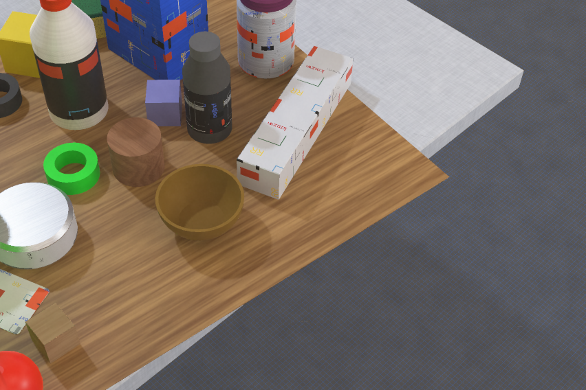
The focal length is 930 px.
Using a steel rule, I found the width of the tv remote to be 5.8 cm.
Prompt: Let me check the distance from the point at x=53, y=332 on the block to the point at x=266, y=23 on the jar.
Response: 39.3 cm

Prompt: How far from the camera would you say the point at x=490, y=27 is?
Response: 225 cm

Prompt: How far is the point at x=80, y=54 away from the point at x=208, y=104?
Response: 13.4 cm

